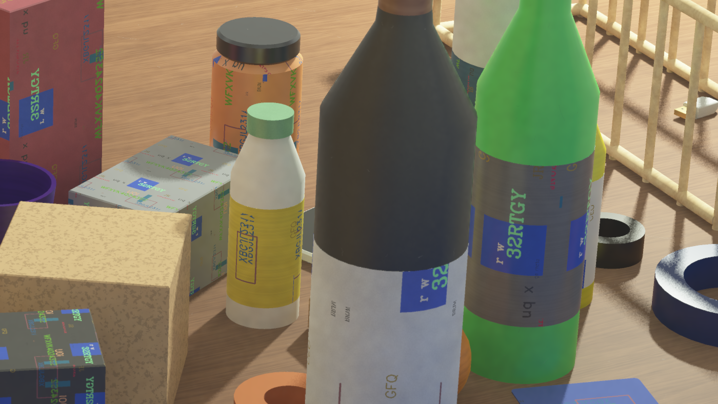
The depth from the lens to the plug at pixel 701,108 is 2.22m.
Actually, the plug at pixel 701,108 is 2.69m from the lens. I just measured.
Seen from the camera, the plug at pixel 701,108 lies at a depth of 2.69m.
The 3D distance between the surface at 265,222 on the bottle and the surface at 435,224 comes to 0.32m.
